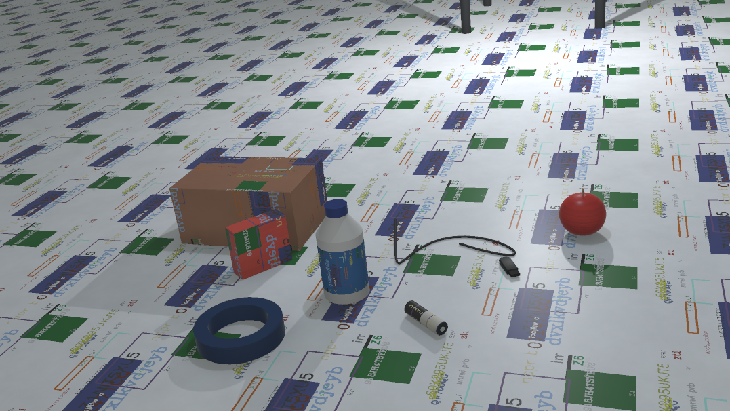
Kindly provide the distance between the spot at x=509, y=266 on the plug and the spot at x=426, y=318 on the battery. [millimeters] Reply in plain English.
Somewhere around 170 millimeters.
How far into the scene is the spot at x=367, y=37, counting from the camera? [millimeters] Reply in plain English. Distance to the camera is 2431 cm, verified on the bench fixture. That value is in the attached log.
That 2431 cm doesn't fit this picture. I'd estimate 2431 millimeters.
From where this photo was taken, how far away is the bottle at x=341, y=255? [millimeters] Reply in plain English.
It's about 1003 millimeters away.
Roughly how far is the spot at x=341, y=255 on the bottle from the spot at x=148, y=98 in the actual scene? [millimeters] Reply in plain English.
Just about 1240 millimeters.
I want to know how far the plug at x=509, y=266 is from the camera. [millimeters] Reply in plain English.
1063 millimeters.
